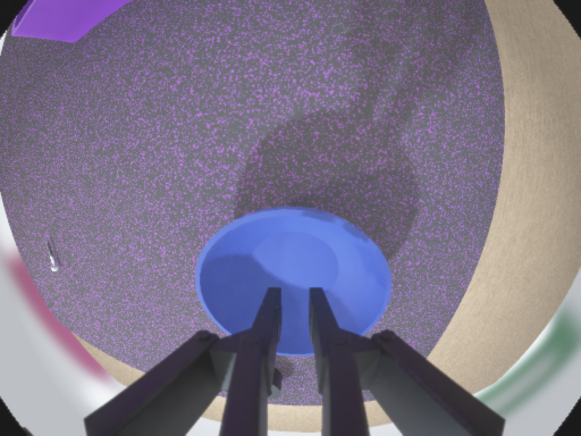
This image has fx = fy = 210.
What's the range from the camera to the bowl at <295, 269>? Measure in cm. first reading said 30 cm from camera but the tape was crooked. roughly 14 cm
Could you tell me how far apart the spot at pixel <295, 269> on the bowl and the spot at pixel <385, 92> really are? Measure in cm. roughly 13 cm
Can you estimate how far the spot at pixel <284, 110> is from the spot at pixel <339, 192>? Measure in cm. roughly 6 cm
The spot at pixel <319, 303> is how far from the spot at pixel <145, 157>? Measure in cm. roughly 15 cm
